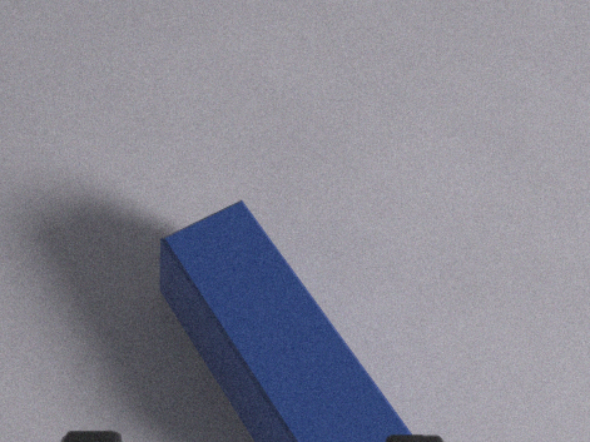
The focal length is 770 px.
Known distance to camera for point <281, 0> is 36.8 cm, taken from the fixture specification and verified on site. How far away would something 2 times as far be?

73.6 cm

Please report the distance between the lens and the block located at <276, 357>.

about 23.1 cm

